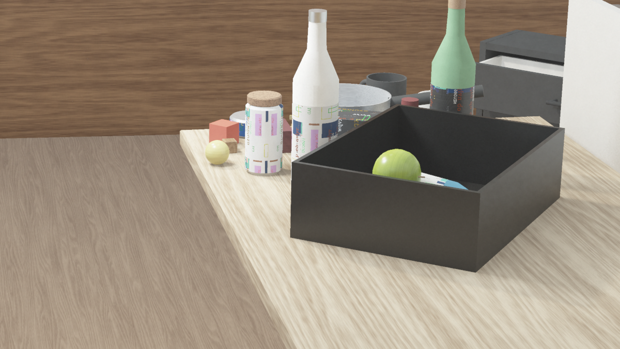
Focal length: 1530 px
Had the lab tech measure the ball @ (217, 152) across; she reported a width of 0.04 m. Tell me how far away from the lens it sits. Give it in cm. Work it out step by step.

Physical size = 4.0 cm (as stated)
Opposite edges: (208, 143), (225, 160)
Apparent size = sqrt((225 - 208)**2 + (160 - 143)**2) = 24 px
Depth = focal length * physical size / apparent size = 1530 * 4.0 / 24 = 255.0 cm
